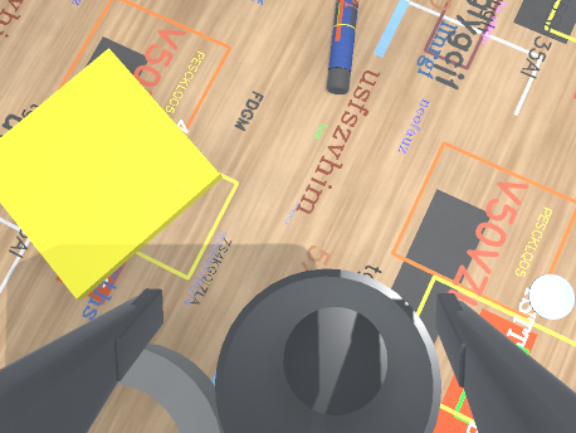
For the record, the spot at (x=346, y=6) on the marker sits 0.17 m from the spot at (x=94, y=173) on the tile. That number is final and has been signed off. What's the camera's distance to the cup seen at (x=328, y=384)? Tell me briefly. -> 0.307 m from the camera.
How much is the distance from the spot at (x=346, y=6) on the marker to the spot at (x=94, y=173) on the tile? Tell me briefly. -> I'll go with the given 0.17 m.
